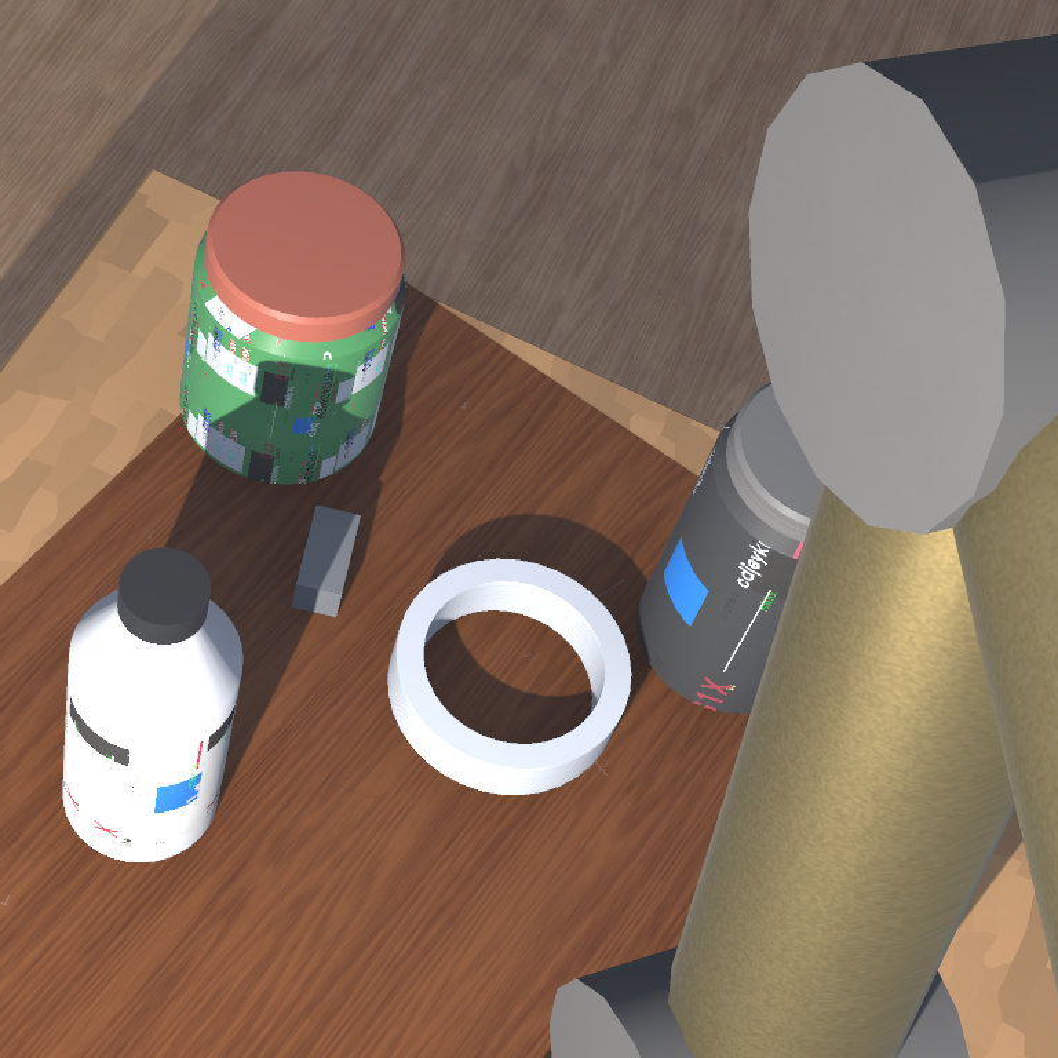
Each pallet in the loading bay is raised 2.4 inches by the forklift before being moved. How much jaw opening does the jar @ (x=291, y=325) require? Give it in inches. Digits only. 3.3
